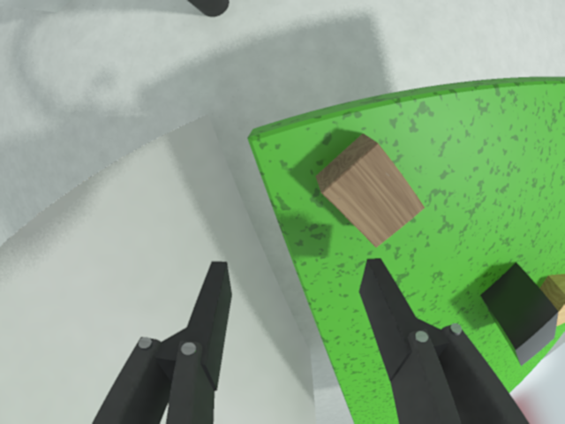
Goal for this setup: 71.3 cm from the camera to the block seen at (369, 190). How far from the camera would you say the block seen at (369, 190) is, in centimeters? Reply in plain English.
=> Measured from the camera, the block seen at (369, 190) is 10.4 cm away.
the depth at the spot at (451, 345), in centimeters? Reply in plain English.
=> The distance between the lens and the spot at (451, 345) is 6.5 cm.
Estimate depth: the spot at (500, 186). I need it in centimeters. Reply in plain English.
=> The distance between the lens and the spot at (500, 186) is 12.4 cm.
